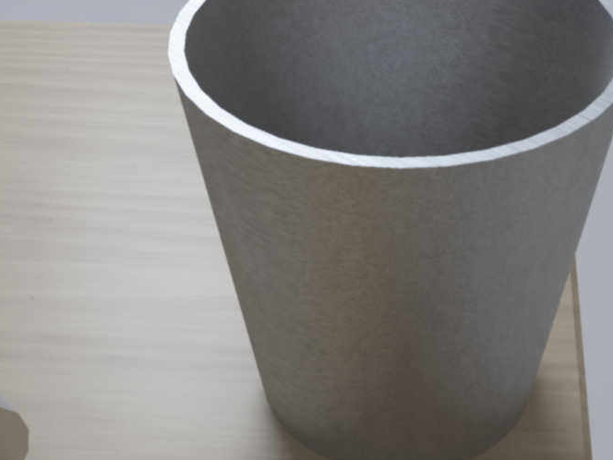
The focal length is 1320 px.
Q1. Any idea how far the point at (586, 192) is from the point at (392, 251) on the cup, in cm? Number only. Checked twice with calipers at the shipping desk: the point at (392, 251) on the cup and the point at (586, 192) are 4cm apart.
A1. 4

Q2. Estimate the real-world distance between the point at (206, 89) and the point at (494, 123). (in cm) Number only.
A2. 6.8

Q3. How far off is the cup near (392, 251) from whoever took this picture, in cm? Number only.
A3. 22.6

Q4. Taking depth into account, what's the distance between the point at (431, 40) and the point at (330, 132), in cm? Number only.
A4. 3.1

